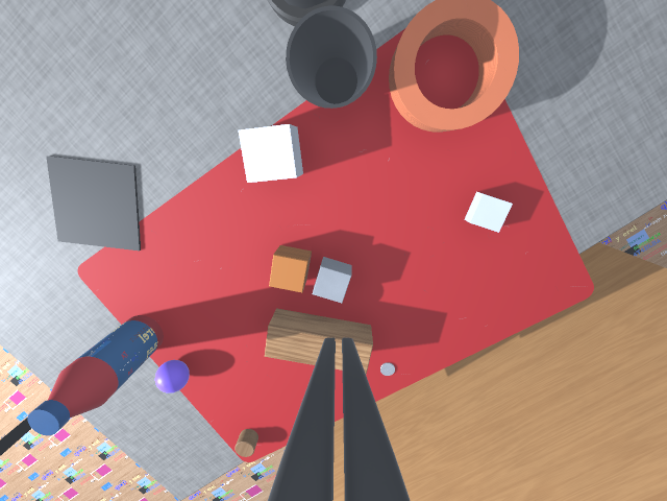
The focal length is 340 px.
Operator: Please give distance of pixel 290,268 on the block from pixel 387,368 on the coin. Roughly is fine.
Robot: 8 inches
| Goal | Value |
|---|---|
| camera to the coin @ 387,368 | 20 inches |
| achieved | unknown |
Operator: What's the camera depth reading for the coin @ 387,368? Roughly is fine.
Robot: 18 inches
